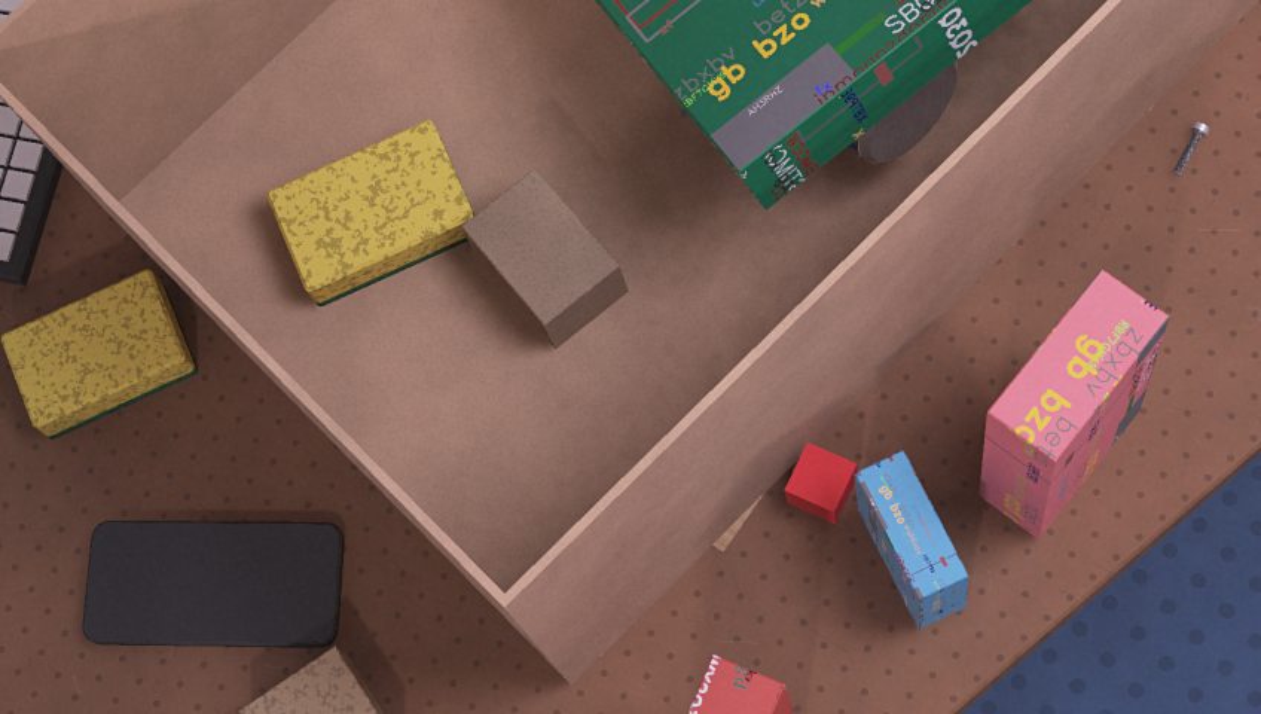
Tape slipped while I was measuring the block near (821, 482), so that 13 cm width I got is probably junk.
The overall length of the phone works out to 14 cm.
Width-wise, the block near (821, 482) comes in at 3 cm.
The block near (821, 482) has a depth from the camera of 129 cm.
